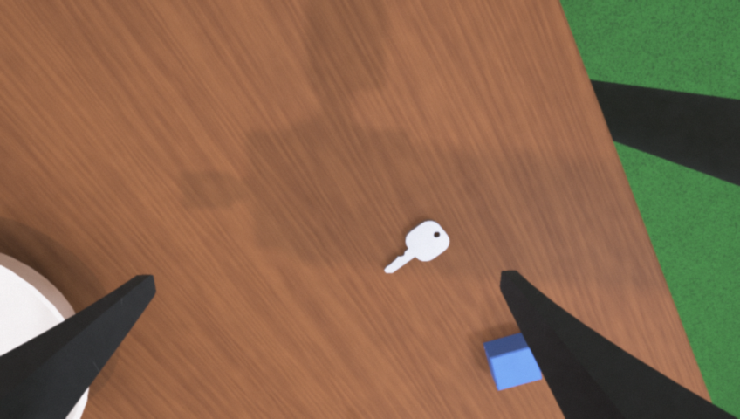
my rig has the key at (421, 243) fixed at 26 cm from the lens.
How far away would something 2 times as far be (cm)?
52 cm

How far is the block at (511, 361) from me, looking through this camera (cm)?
about 28 cm

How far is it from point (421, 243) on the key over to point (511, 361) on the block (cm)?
about 10 cm

